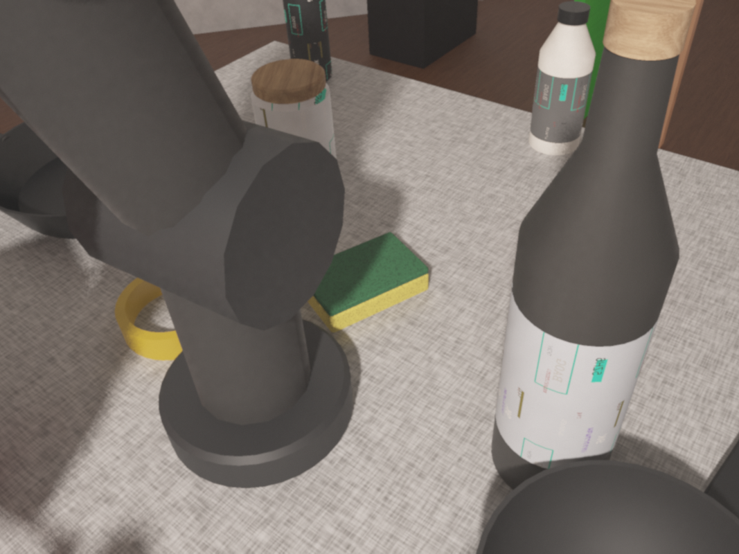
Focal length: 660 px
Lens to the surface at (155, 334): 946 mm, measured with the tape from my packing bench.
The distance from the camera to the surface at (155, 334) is 946 mm.
